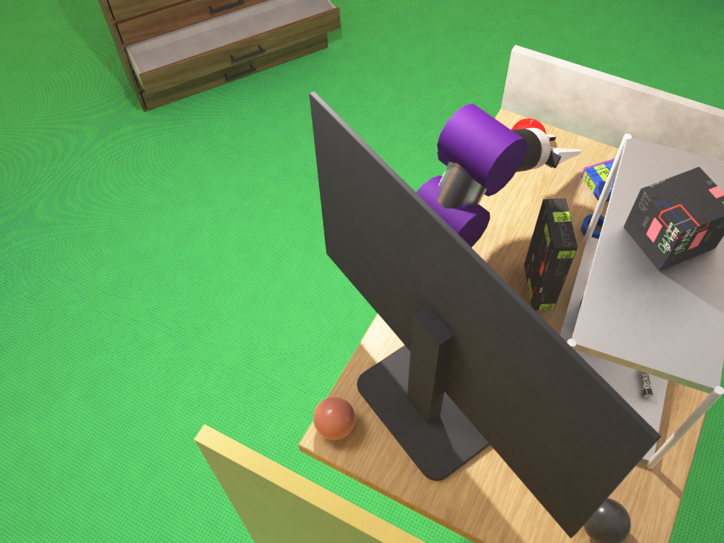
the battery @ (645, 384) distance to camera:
117 cm
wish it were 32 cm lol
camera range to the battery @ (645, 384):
117 cm
